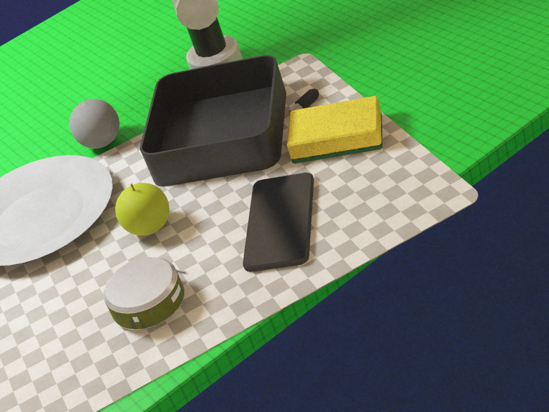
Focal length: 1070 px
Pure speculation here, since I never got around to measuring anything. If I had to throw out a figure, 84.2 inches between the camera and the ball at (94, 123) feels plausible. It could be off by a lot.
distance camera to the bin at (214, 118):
56.3 inches
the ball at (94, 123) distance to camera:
55.4 inches
